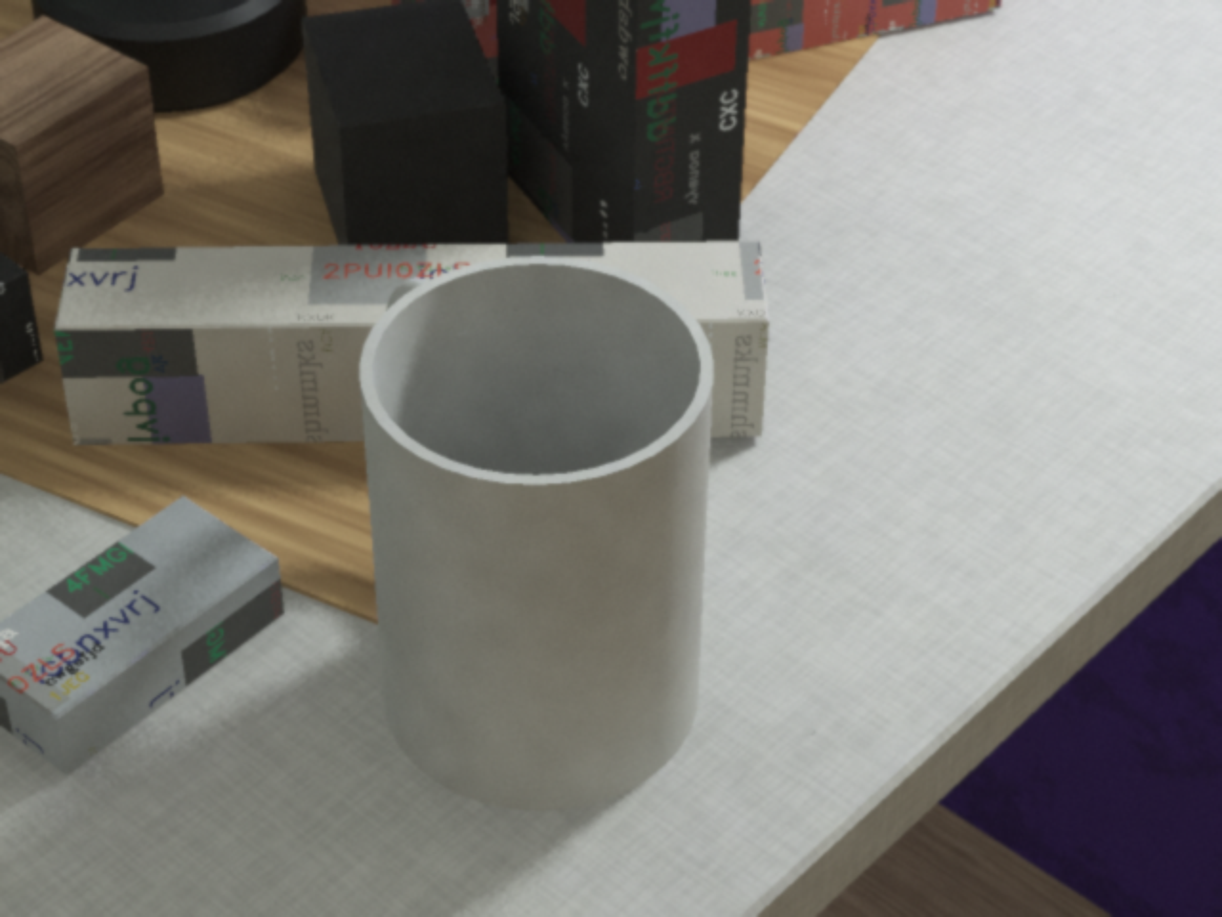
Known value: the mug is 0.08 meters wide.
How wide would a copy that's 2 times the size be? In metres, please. 0.16
